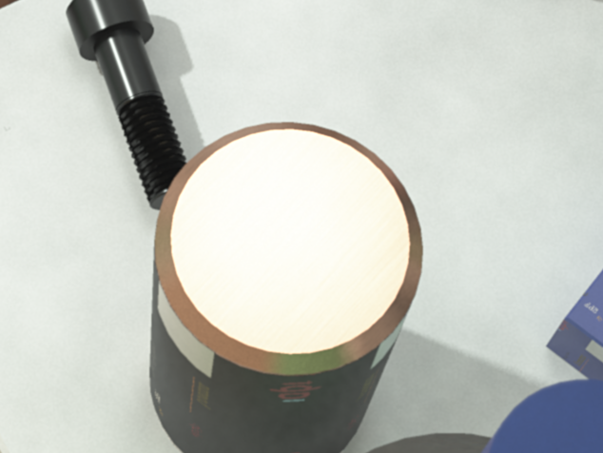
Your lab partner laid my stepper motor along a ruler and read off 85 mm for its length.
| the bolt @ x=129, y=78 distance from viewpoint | 593 mm |
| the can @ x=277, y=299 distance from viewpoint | 464 mm |
